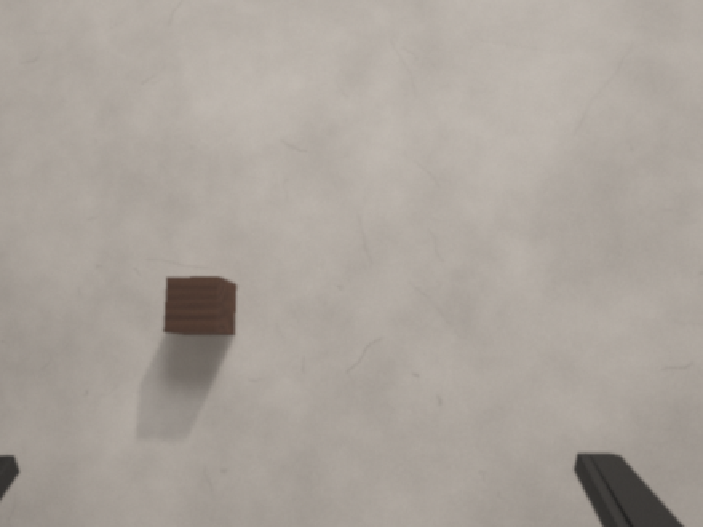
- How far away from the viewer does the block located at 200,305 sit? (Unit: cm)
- 22.3cm
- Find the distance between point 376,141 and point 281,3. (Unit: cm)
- 8.8cm
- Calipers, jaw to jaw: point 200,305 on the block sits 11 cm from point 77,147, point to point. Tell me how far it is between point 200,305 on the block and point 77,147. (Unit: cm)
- 11cm
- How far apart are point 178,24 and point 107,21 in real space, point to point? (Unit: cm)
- 3.8cm
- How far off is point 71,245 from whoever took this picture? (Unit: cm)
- 24.5cm
